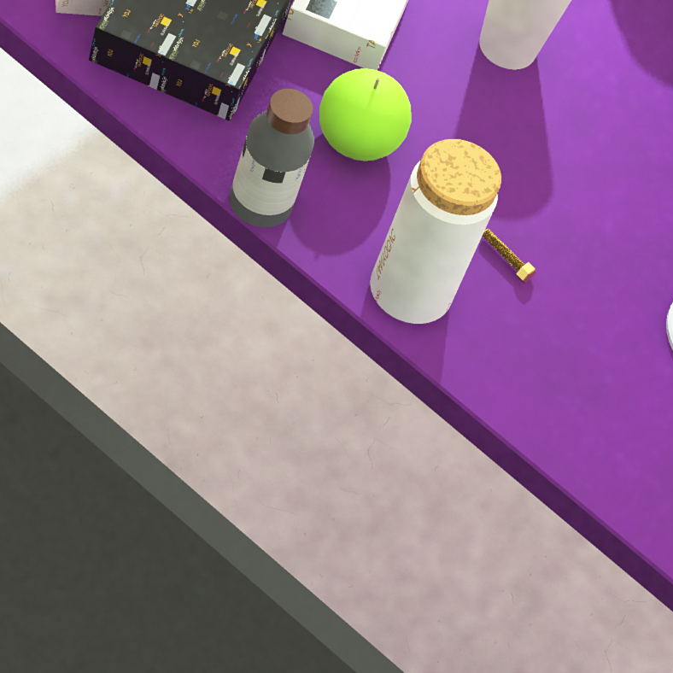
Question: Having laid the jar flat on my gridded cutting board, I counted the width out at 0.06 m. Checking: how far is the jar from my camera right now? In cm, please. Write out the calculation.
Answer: Actual size ~ 6.0 cm (as stated)
Edge pixels: (396, 214), (476, 248)
Size in the image = sqrt((476 - 396)**2 + (248 - 214)**2) = 87 px
Focal length ~ 2360 px
Depth = focal length * actual size / size in the image = 2360 * 6.0 / 87 = 162.8 cm
